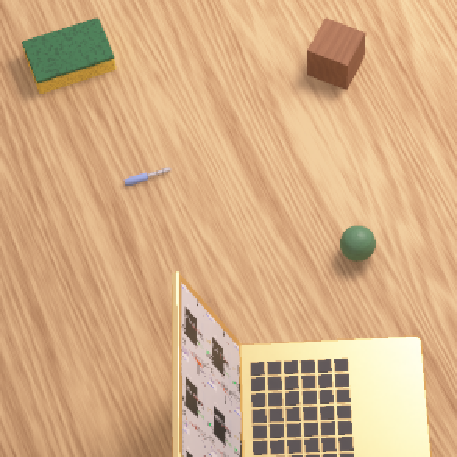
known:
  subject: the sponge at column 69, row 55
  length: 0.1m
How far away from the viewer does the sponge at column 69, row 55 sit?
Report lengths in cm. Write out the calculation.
Real span ~ 10.0 cm (as stated)
Endpoints: (29, 68), (108, 42)
Span in pixels = sqrt((108 - 29)**2 + (68 - 42)**2) = 83 px
Focal length ~ 1800 px
Depth = focal length * real span / span in pixels = 1800 * 10.0 / 83 = 216.9 cm
